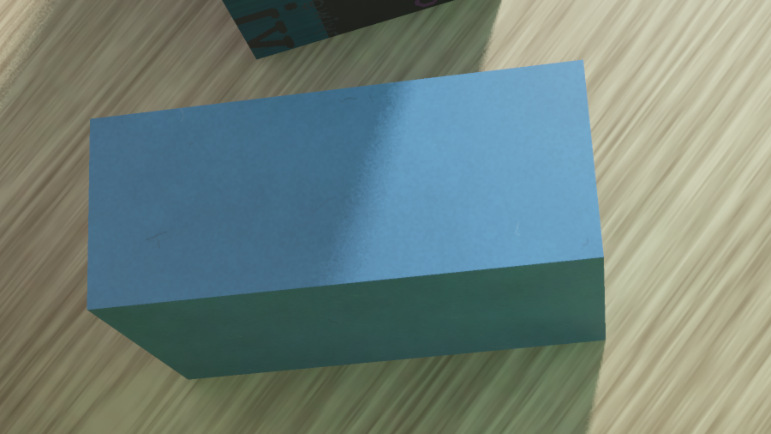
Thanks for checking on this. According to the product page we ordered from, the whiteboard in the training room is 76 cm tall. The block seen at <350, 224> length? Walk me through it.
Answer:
Depth ~ 22.2 cm
Edges: (88, 250), (597, 199)
Size in pixels = sqrt((597 - 88)**2 + (250 - 199)**2) = 512 px
Focal length ~ 1250 px
Physical size = depth * size in pixels / focal length = 22.2 * 512 / 1250 = 9.1 cm
